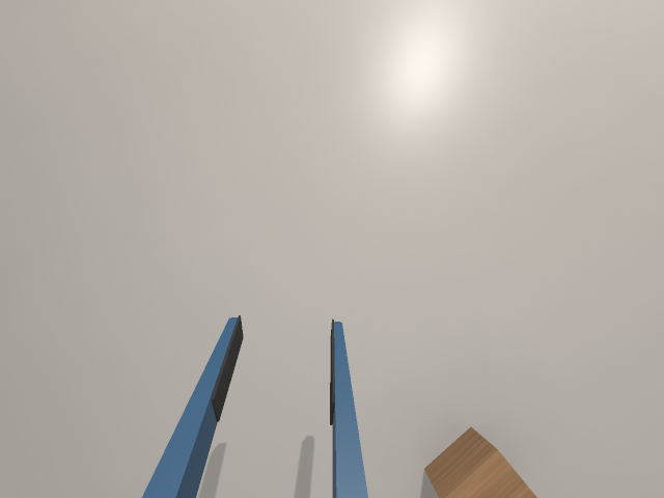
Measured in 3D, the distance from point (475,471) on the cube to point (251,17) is 23.6 cm.
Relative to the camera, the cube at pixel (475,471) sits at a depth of 10.5 cm.
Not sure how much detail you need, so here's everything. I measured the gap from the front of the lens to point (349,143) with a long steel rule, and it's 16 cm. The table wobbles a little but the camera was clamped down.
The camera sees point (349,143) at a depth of 16 cm.
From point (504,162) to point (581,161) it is 3.4 cm.
